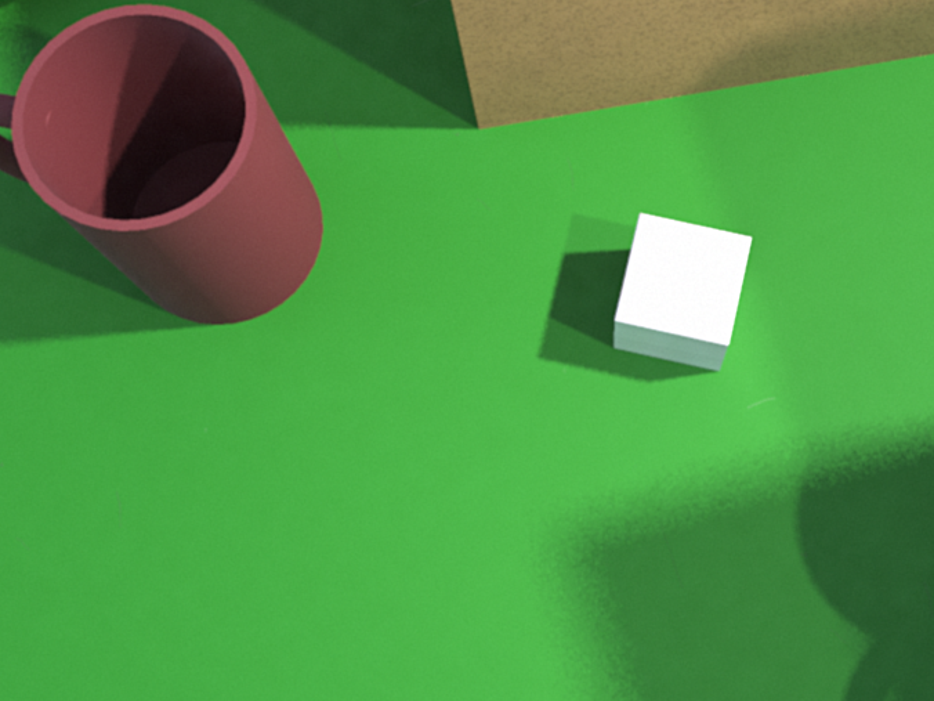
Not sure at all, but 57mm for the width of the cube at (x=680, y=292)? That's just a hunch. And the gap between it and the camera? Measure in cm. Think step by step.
Actual size ≈ 3.6 cm
Edge pixels: (625, 280), (735, 304)
Size in pixels = √((735 − 625)² + (304 − 280)²) = 113 px
Focal length ≈ 1430 px
Depth = focal length × actual size / size in pixels = 1430 × 3.6 / 113 = 45.6 cm
